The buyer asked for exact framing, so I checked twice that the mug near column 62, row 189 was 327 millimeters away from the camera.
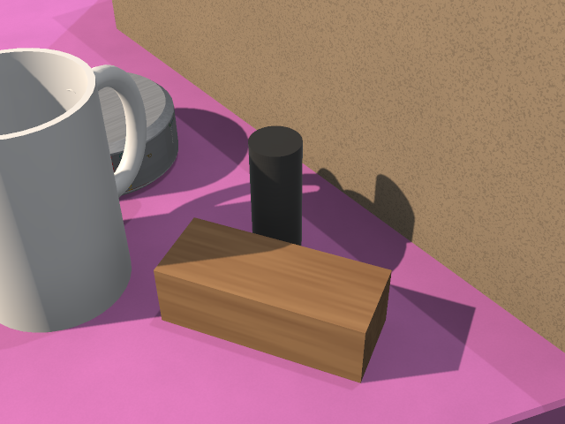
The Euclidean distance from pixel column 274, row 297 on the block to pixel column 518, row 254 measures 120 millimeters.
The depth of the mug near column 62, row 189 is 327 millimeters.
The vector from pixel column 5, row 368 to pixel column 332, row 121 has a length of 222 millimeters.
